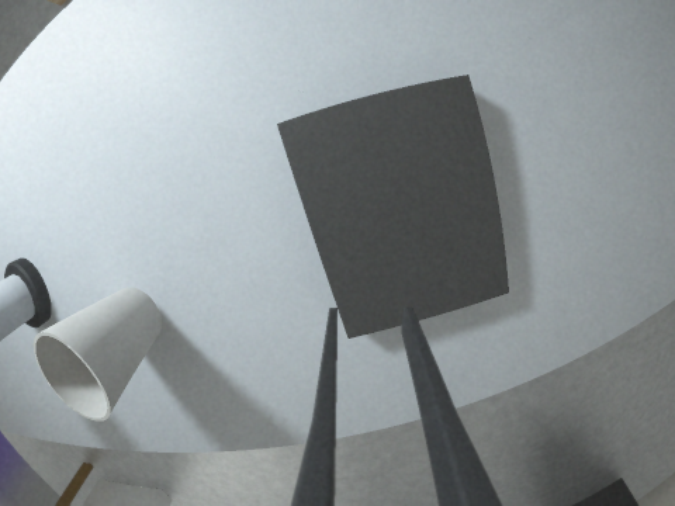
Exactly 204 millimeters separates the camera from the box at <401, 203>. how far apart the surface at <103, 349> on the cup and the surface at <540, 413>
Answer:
It comes to 1614 millimeters.
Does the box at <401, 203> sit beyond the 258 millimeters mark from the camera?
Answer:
no
